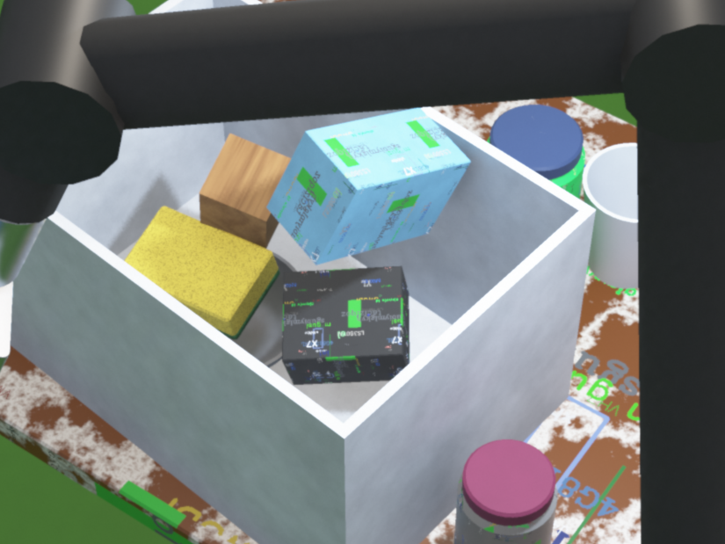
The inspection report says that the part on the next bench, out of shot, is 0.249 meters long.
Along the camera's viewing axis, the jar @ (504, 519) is 1.204 meters out.
